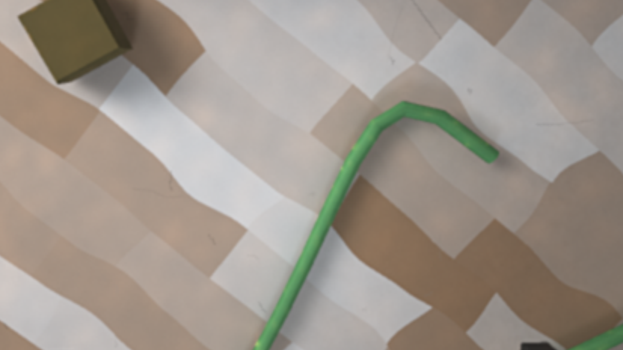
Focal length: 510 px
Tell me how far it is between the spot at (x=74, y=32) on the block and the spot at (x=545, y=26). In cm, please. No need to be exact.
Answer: 16
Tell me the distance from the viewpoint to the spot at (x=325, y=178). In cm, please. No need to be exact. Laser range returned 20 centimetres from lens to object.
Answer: 20
